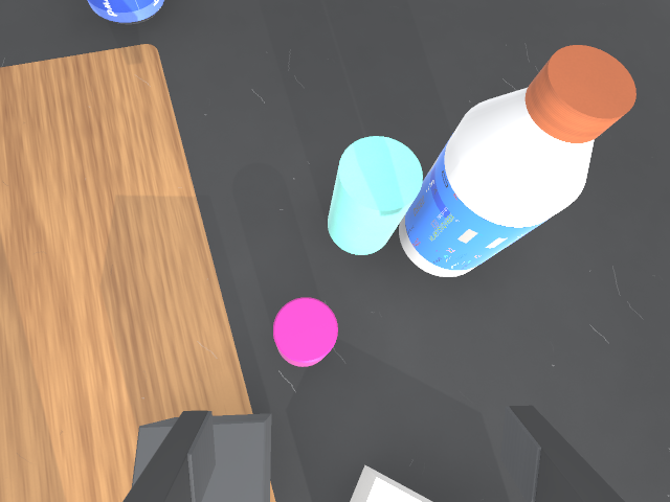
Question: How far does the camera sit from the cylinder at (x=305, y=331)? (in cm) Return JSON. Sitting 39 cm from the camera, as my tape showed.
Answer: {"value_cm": 39}

